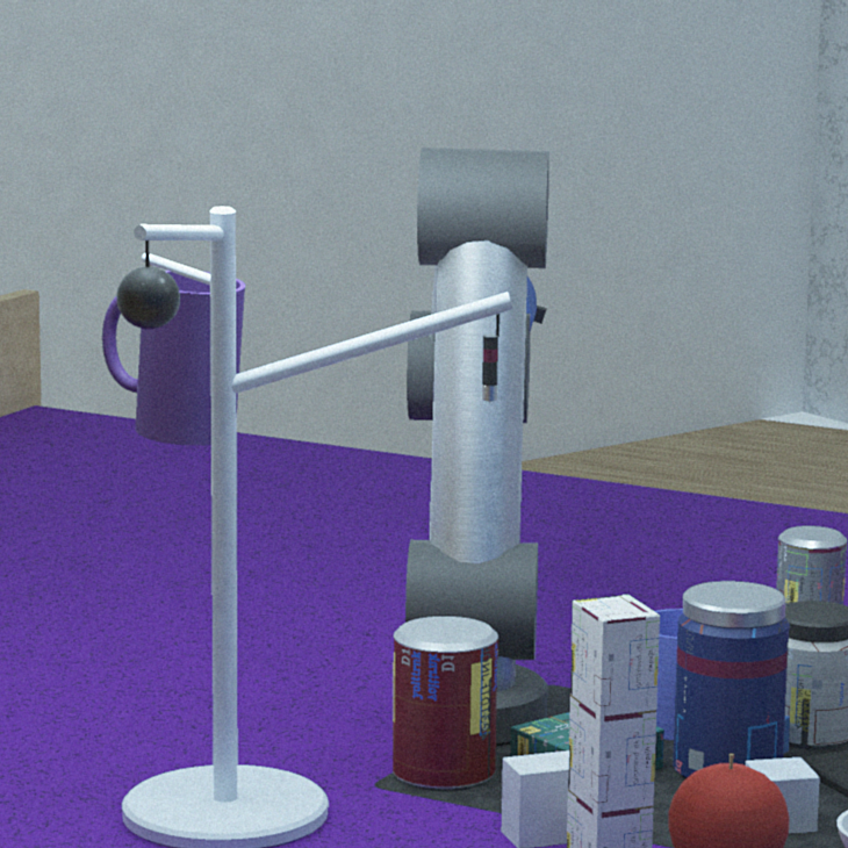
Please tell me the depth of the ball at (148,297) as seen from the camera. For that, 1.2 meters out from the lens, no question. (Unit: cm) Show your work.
Distance = 120.0 cm (given)
There's nothing to calculate: the depth is 120.0 cm.
